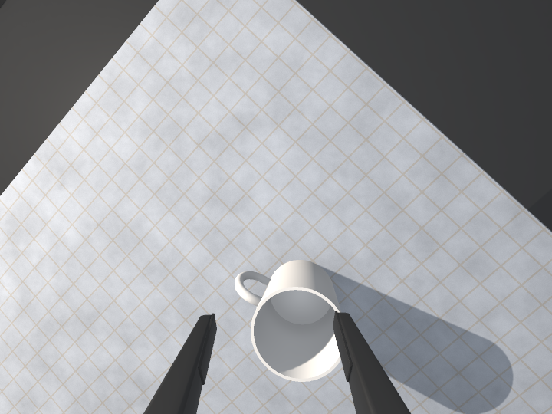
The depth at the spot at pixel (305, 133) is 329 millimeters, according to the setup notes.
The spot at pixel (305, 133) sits 329 millimeters from the camera.
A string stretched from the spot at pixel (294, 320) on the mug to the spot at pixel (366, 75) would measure 340 millimeters.
